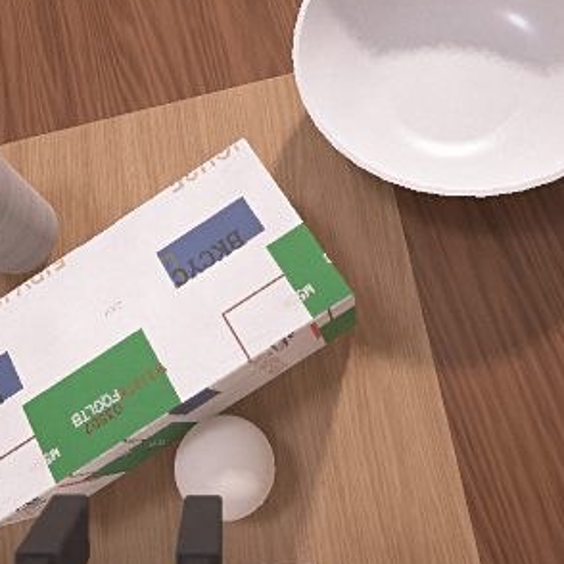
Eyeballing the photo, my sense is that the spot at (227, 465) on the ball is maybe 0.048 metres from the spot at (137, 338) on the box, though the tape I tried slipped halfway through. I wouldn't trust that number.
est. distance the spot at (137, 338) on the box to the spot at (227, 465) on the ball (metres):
0.067
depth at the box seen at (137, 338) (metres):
0.238
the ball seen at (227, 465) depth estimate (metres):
0.249
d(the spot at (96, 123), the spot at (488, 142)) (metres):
0.23
